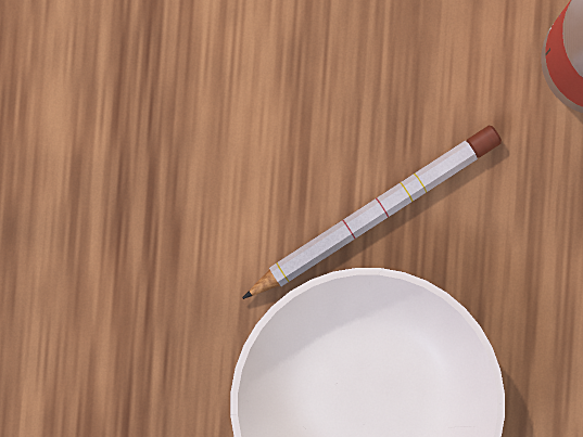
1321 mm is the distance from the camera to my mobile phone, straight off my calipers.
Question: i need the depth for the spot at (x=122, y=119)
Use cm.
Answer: 64.5

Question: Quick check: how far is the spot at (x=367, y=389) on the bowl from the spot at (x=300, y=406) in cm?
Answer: 3

